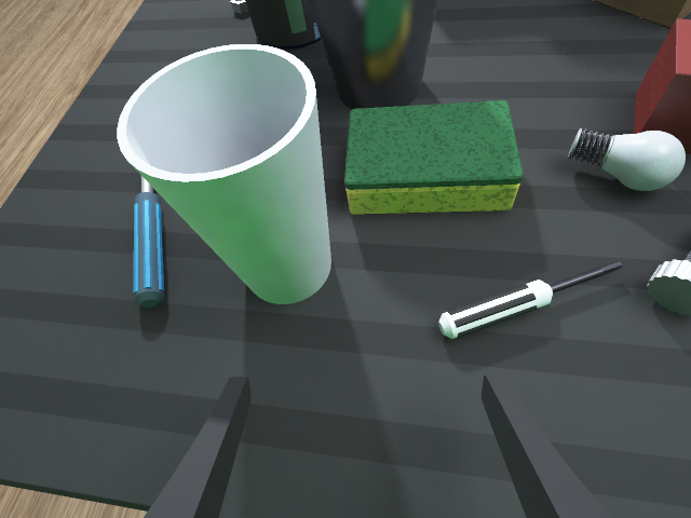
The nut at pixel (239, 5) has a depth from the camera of 35.8 centimetres.
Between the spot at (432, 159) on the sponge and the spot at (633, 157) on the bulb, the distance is 9.7 centimetres.
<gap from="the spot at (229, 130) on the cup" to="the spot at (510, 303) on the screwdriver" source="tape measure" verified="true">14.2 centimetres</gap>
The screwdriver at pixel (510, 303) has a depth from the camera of 18.7 centimetres.
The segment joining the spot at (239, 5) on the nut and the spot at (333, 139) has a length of 18 centimetres.
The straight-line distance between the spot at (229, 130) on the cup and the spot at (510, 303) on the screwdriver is 14.2 centimetres.
